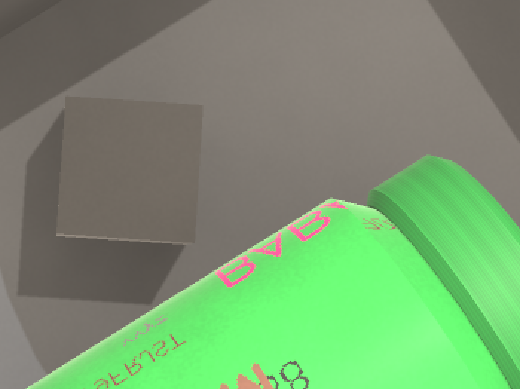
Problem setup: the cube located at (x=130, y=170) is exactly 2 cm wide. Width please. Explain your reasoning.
Physical span ≈ 2.0 cm (given)
No estimate is needed, so the answer is 2.0 cm.
